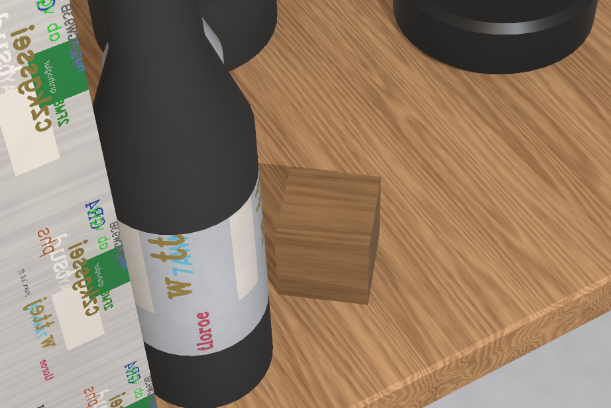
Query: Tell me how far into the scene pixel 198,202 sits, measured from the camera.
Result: About 0.43 metres.
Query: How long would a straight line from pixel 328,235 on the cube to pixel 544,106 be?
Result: Around 0.166 metres.
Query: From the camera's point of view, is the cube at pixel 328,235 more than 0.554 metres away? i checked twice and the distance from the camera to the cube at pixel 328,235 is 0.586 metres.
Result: Yes.
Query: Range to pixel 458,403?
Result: The depth is 1.382 metres.
